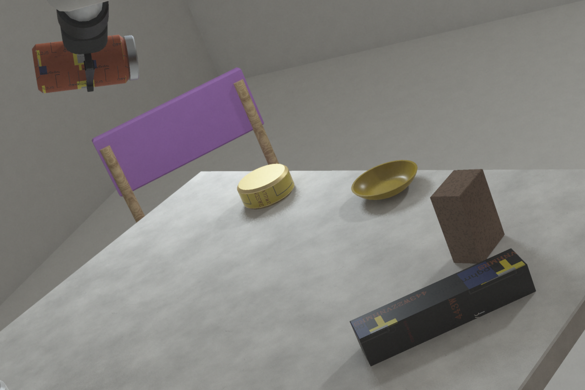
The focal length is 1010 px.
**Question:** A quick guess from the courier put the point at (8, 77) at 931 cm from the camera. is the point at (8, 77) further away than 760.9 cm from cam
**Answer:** no

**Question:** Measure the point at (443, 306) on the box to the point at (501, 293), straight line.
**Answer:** around 6.4 cm

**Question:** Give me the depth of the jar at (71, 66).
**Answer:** around 142.9 cm

